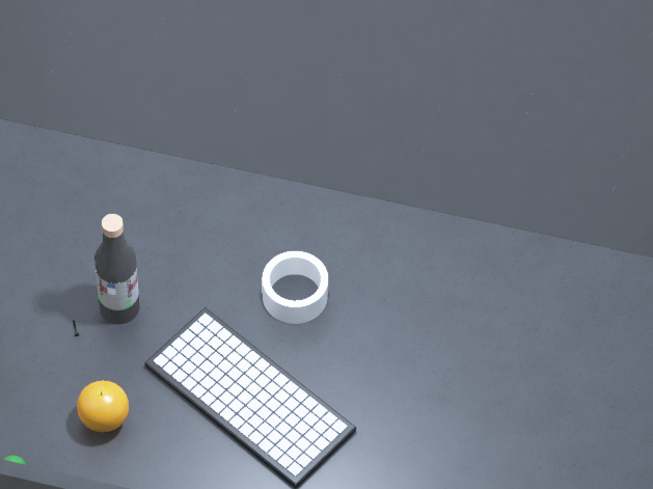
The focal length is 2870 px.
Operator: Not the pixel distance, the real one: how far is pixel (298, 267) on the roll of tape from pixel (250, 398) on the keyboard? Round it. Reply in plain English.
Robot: Around 0.2 meters.
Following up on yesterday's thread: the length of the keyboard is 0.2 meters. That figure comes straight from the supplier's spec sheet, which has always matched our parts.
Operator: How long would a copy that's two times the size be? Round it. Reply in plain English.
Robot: Going by the figure you gave, it's 0.4 meters.
